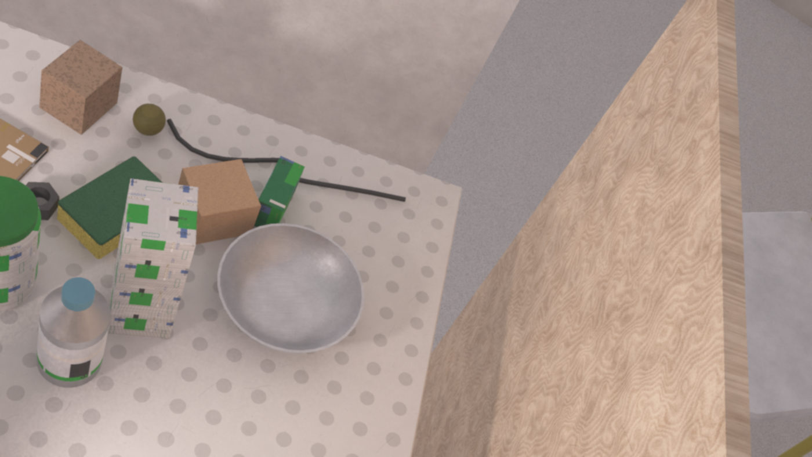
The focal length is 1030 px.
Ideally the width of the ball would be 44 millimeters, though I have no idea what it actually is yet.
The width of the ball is 38 millimeters.
